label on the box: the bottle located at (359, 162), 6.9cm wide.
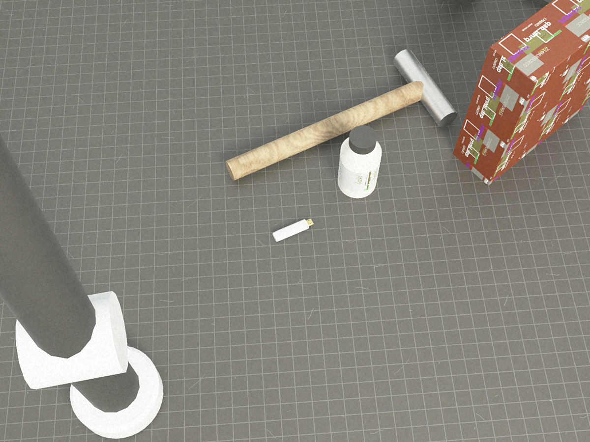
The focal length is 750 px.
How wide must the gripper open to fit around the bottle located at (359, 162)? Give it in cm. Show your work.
True size ≈ 6.9 cm (your figure)
No estimate is needed, so the answer is 6.9 cm.
